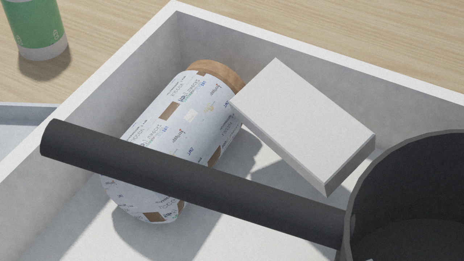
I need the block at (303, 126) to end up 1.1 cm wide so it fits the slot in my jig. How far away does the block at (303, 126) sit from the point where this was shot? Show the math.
Real size ≈ 5.2 cm
Edge pixels: (276, 153), (326, 97)
Apparent size = √((326 - 276)² + (153 - 97)²) = 75 px
Focal length ≈ 540 px
Depth = focal length × real size / apparent size = 540 × 5.2 / 75 = 37.4 cm
